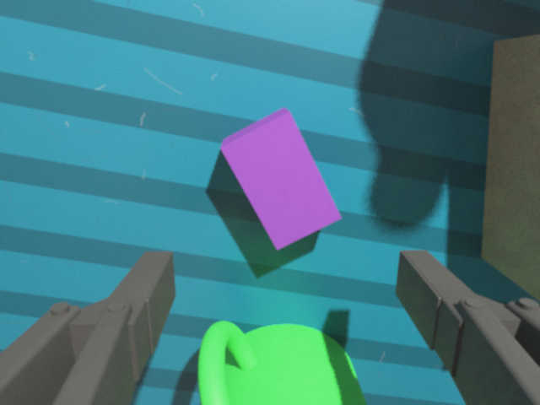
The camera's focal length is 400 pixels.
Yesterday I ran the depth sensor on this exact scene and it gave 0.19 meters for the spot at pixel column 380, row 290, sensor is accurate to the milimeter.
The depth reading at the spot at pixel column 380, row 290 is 0.19 meters.
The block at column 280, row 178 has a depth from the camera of 0.148 meters.
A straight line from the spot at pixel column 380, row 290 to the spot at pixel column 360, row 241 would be 0.028 meters long.
